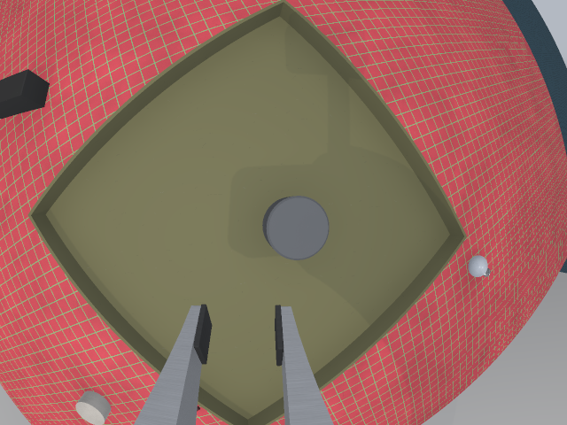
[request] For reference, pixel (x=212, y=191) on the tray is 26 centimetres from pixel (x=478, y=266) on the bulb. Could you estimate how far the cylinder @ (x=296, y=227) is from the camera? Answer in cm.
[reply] 15.9
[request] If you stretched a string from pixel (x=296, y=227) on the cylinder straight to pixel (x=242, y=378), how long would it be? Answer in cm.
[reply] 13.7
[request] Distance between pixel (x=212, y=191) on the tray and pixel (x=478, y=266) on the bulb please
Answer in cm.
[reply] 26
